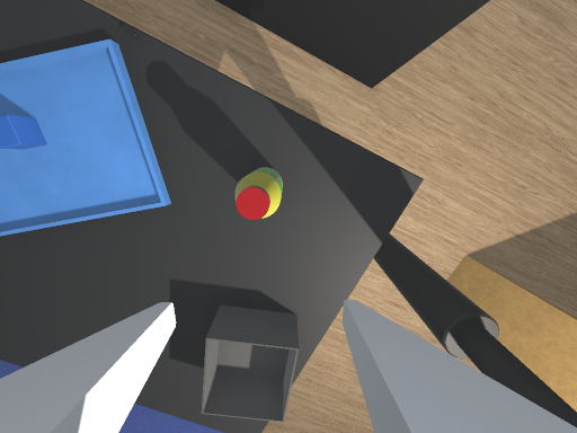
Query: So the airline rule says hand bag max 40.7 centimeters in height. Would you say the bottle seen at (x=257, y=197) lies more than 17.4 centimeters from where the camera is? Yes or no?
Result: Yes.
